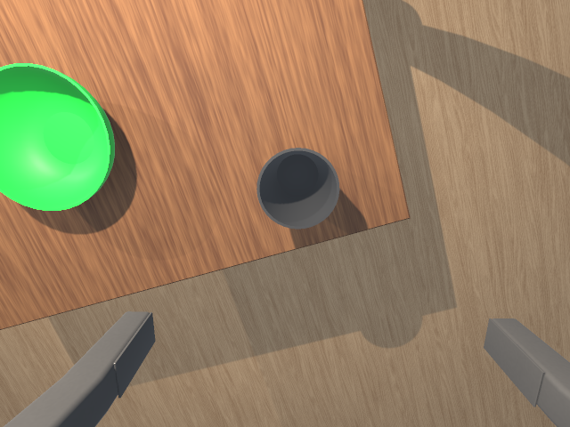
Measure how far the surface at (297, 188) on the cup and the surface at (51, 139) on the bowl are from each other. 33.3 cm
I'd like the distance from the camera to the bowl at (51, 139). 45.1 cm
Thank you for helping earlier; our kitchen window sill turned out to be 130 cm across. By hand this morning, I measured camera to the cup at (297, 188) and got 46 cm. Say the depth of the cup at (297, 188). 46 cm
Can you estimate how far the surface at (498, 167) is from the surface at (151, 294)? 124.2 cm
